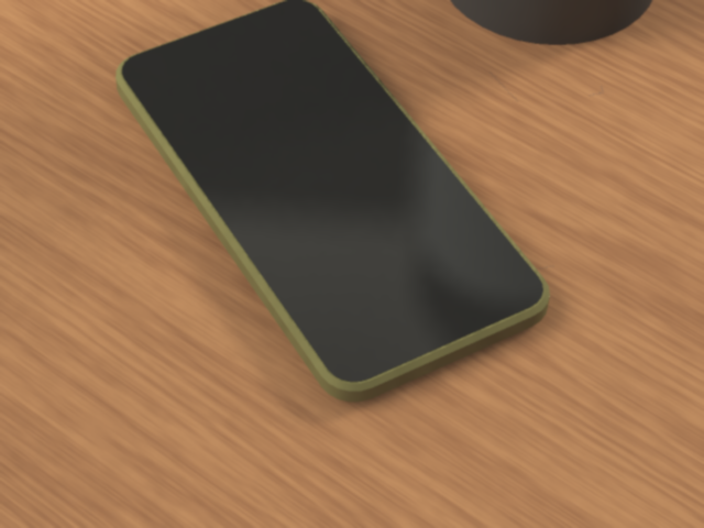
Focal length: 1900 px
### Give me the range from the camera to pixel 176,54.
I'd say 61 centimetres.

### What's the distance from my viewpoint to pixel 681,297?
The camera is 55.7 centimetres from pixel 681,297.

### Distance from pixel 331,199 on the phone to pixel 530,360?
Around 7.9 centimetres.

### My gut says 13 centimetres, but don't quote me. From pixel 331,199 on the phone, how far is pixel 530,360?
Roughly 7.9 centimetres.

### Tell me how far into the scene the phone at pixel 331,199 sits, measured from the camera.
Roughly 56.9 centimetres.

